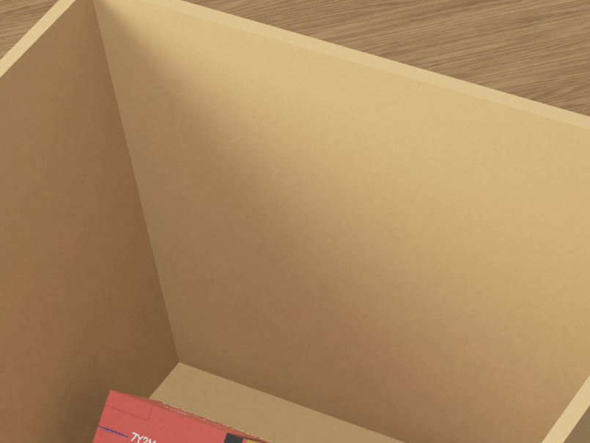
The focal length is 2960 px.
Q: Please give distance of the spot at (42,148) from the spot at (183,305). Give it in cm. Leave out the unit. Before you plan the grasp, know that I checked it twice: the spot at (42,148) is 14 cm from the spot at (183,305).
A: 14
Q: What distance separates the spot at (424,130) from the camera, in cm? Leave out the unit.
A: 114.7
